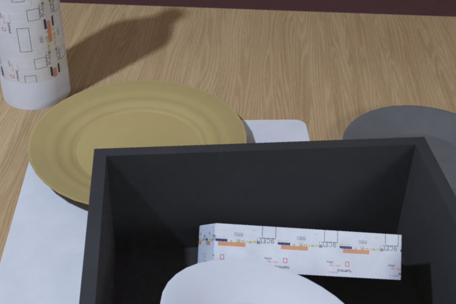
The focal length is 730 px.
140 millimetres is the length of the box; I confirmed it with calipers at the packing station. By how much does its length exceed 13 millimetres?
That would be 127 millimetres.
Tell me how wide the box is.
29 millimetres
